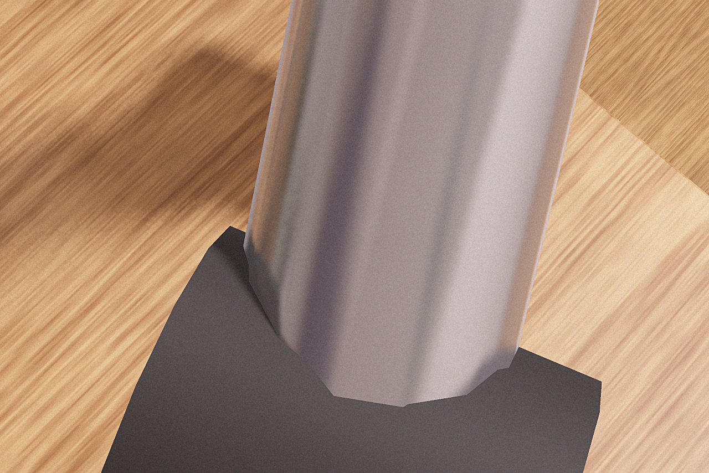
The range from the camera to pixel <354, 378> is 31cm.
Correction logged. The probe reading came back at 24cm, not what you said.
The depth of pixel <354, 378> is 24cm.
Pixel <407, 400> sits 24cm from the camera.
